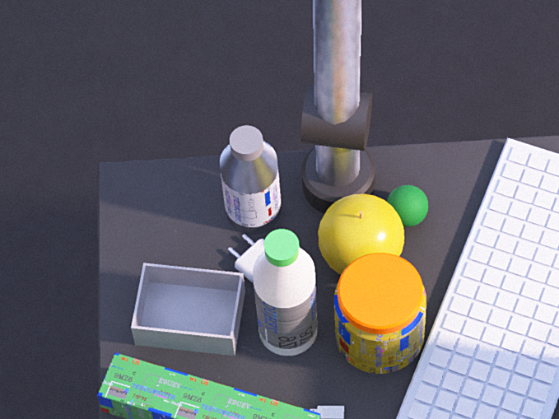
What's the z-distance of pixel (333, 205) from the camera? 1.89 m
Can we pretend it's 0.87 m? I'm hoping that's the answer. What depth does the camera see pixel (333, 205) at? 1.89 m
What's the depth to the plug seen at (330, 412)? 1.84 m
